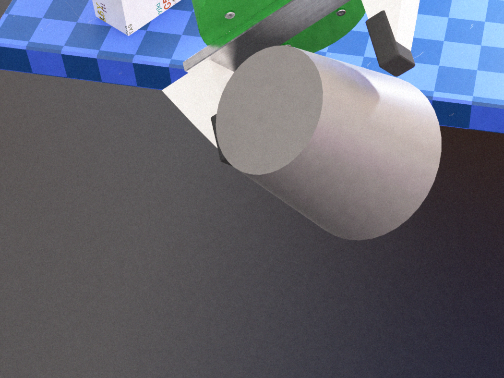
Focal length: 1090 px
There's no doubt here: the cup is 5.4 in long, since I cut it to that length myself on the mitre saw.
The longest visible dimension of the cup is 5.4 in.
